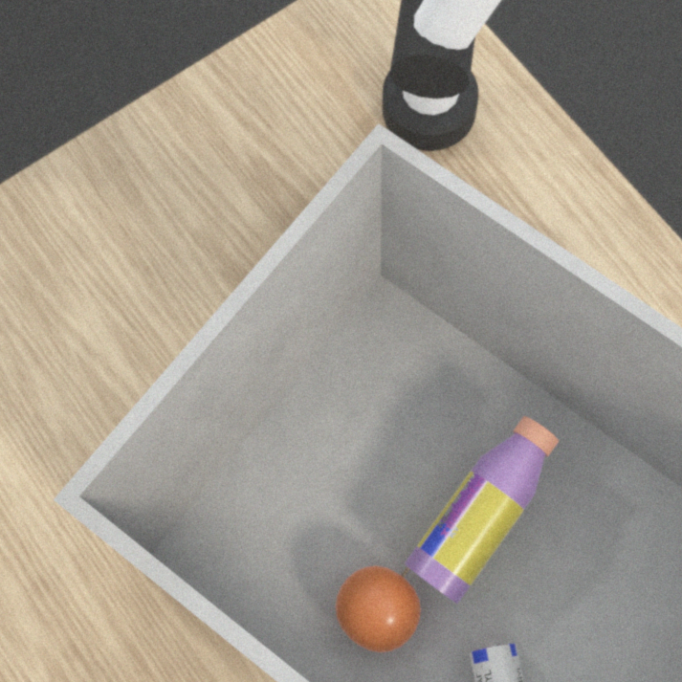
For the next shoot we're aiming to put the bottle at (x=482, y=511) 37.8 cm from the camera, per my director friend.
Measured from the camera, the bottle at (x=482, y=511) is 80.8 cm away.
